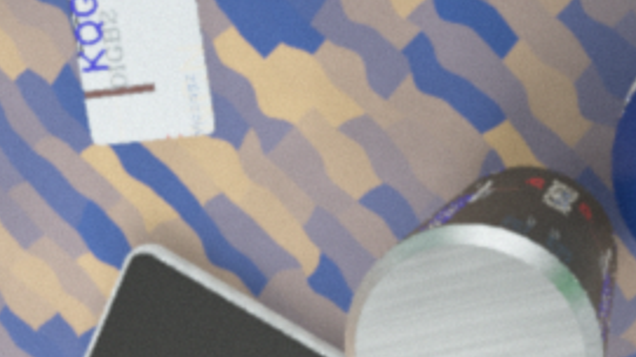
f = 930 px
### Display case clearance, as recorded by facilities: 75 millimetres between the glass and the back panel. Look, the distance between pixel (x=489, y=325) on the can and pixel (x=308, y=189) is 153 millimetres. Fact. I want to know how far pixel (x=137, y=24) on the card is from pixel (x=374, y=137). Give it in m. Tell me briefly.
0.104 m

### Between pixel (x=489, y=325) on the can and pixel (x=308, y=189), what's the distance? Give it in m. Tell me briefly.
Straight line: 0.153 m.

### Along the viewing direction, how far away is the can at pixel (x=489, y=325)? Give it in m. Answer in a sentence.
It's 0.222 m away.

